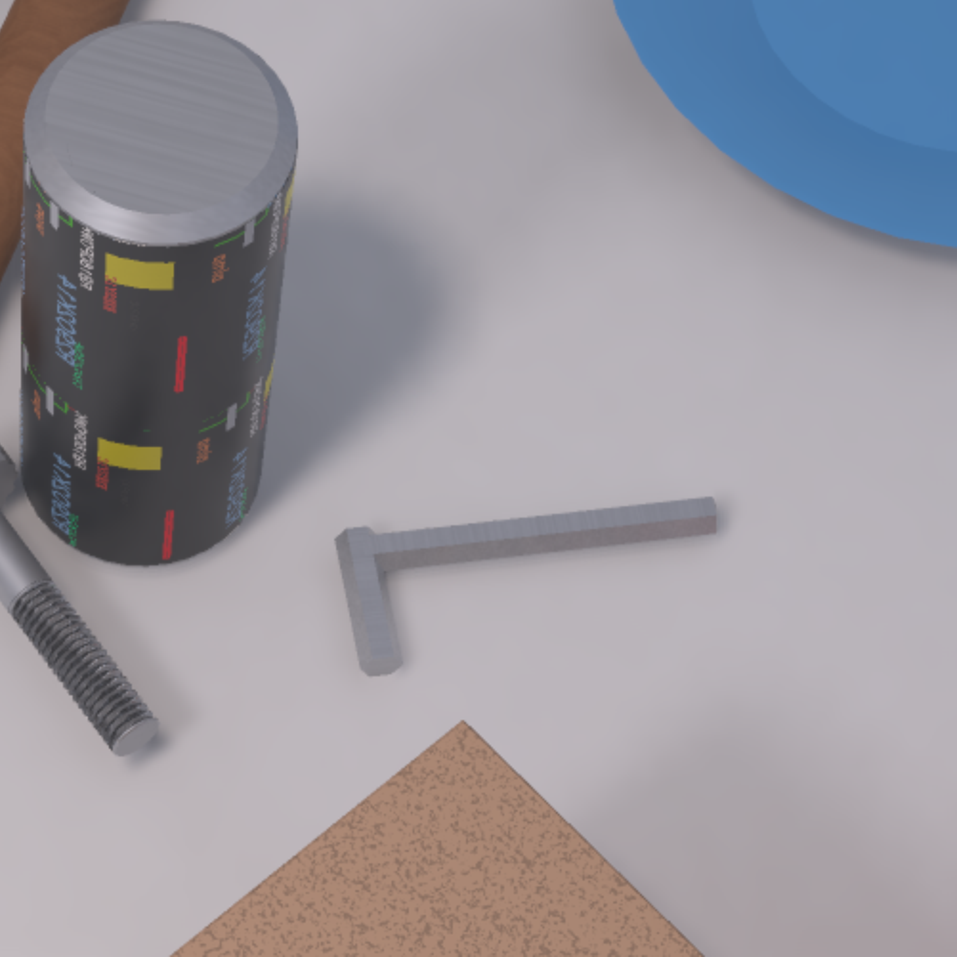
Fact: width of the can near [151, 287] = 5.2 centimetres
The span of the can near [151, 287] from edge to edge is 5.2 centimetres.
